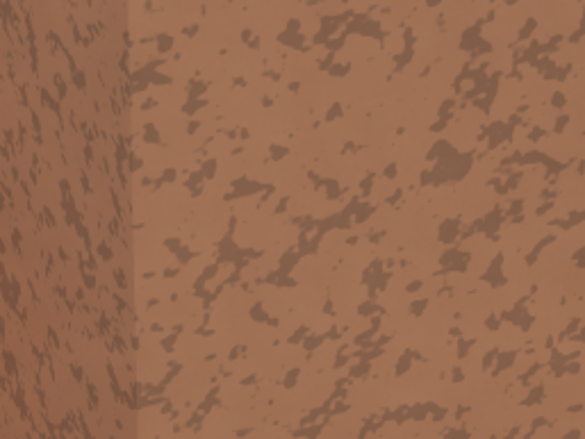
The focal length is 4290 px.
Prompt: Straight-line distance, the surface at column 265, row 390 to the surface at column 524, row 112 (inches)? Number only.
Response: 2

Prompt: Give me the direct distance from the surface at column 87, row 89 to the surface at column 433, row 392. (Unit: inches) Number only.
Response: 2.9

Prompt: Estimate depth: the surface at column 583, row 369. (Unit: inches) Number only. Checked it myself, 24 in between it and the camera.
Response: 24

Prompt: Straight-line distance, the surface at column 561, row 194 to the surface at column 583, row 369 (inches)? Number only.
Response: 1.3

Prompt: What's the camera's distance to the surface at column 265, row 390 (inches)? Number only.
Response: 23

